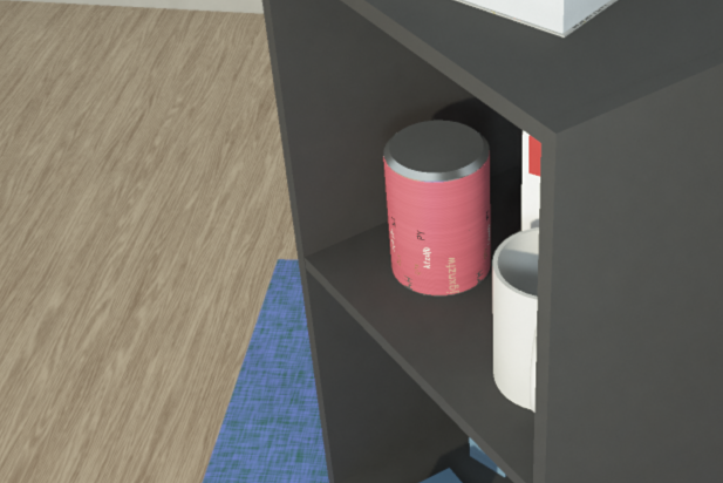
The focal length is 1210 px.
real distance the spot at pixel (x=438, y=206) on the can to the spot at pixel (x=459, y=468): 0.36 m
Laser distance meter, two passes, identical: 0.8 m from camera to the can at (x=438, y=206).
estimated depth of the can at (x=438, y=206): 0.8 m
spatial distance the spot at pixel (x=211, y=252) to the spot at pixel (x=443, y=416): 1.53 m
